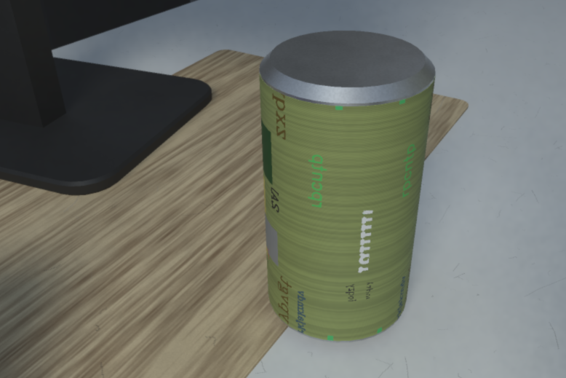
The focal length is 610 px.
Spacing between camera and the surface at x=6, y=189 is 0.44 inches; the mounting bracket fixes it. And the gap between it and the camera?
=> It looks closer to 15 inches, so I'd double-check that 0.44 inches.
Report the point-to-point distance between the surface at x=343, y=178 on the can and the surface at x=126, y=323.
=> 5.2 inches
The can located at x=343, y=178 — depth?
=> 8.6 inches
